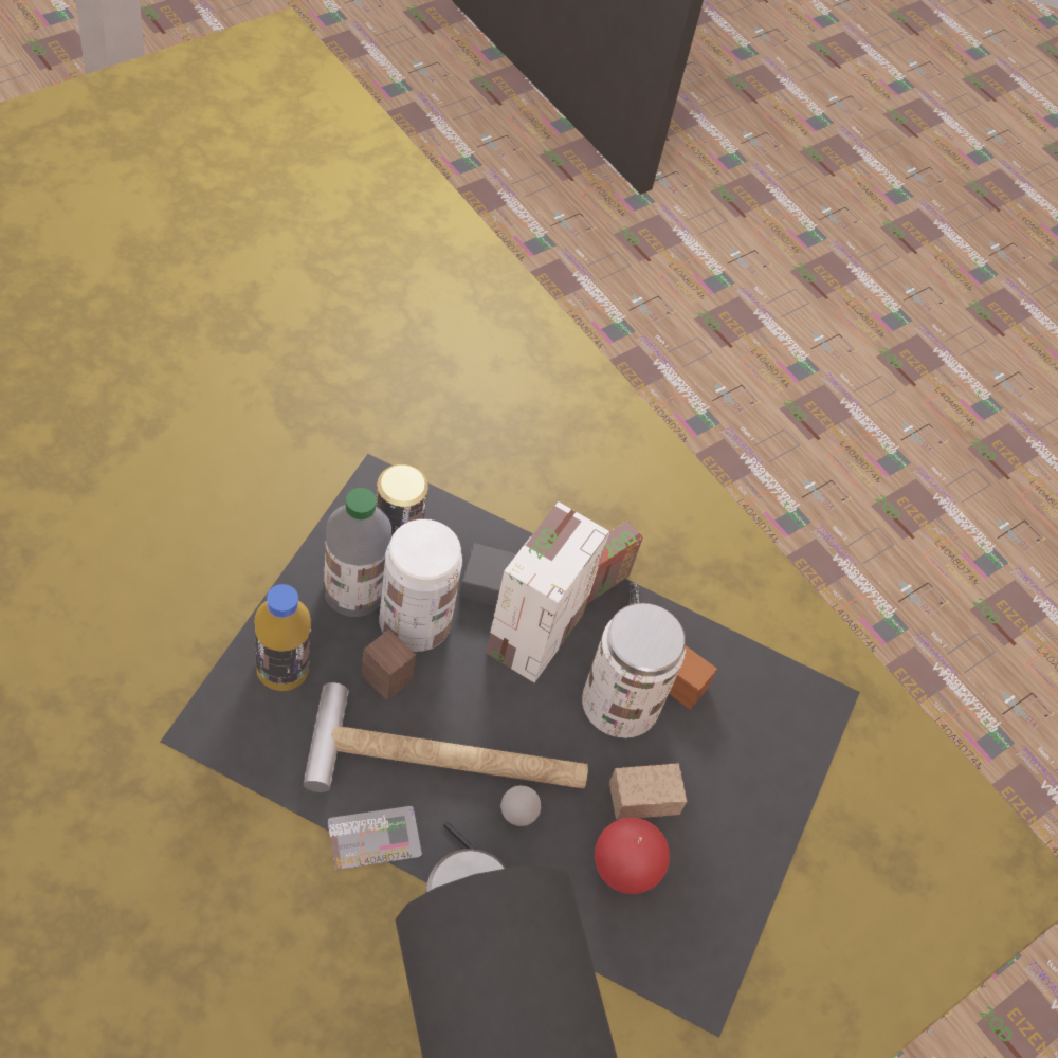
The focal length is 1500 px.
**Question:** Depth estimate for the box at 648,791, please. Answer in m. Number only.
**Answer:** 1.51

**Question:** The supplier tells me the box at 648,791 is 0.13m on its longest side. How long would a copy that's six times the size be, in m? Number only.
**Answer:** 0.78

